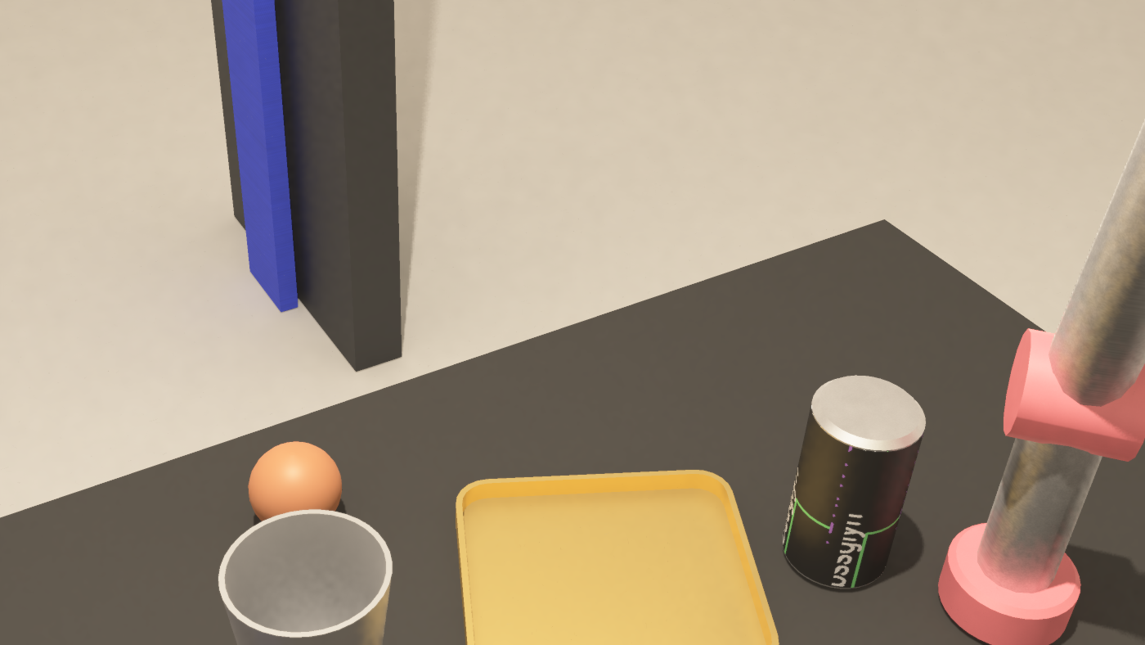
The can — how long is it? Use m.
0.133

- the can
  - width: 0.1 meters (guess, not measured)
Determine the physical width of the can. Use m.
0.064

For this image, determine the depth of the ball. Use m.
0.81

